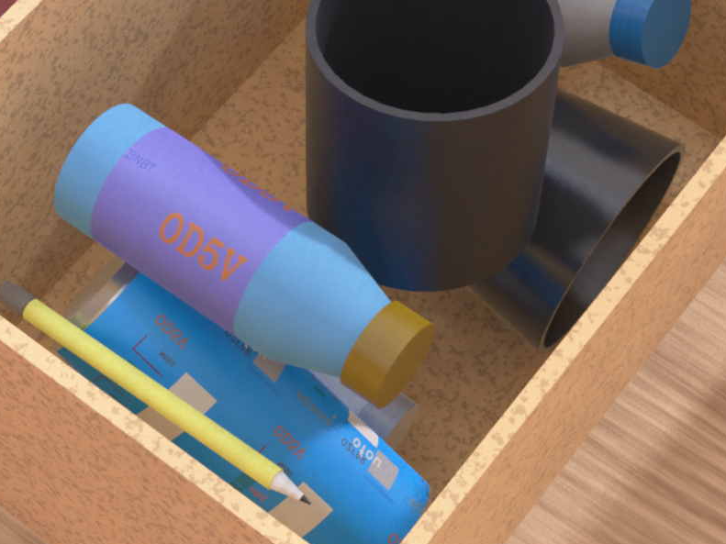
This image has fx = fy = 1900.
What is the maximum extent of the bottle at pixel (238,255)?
124 millimetres
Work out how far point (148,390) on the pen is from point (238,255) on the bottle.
56 millimetres
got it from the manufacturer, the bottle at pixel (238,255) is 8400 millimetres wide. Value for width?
I think there's been a mix-up: it looks like 41 millimetres, not 8400 millimetres.
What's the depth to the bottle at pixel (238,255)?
559 millimetres
